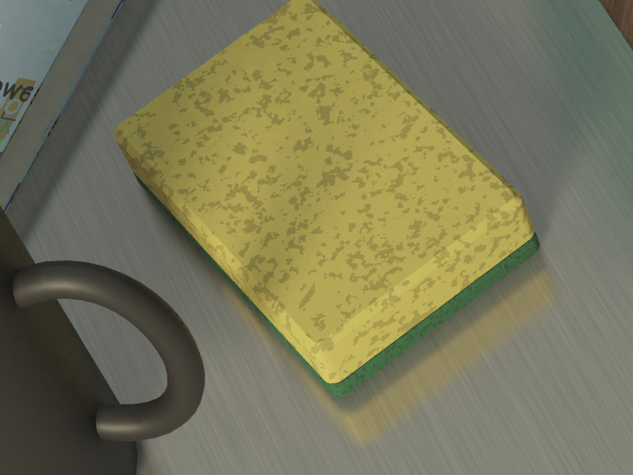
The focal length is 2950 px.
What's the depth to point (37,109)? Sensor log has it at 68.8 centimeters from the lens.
68.8 centimeters.
